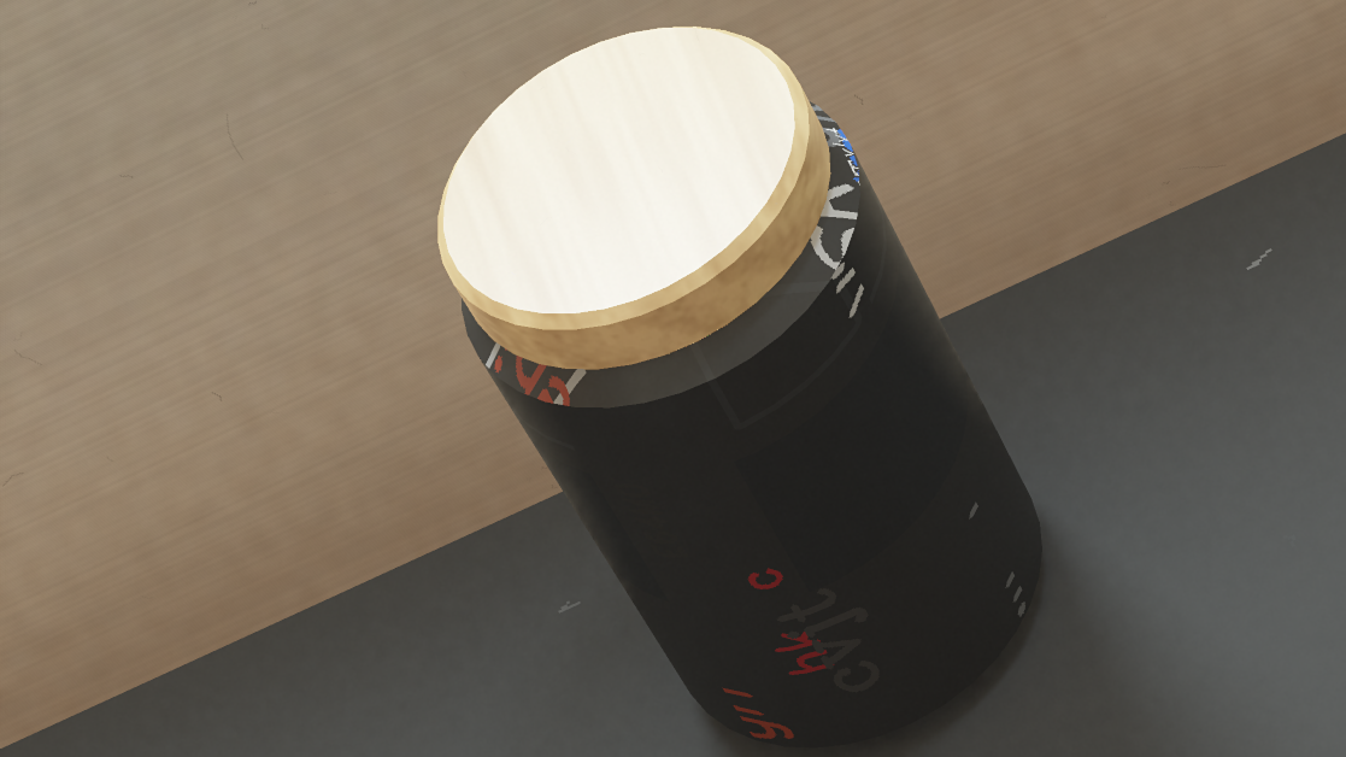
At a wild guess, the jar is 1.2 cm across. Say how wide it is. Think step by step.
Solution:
Depth ~ 85.4 cm
Edge pixels: (558, 483), (926, 293)
Span in pixels = sqrt((926 - 558)**2 + (483 - 293)**2) = 414 px
Focal length ~ 4650 px
Actual span = depth * span in pixels / focal length = 85.4 * 414 / 4650 = 7.6 cm
